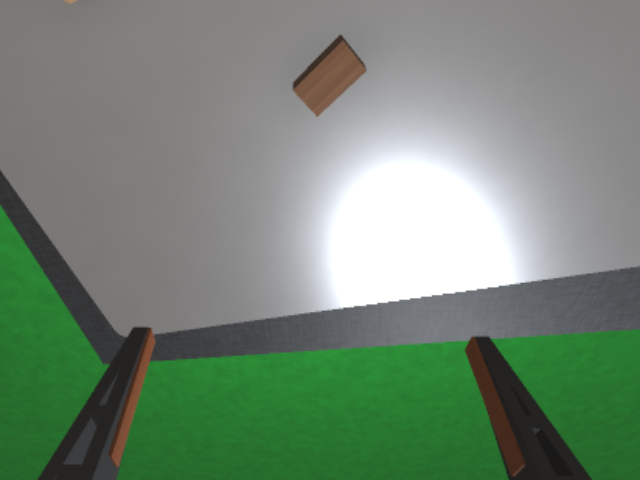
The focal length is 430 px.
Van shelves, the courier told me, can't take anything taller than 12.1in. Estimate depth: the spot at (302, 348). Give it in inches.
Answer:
21in
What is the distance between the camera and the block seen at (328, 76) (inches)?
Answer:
12.8in
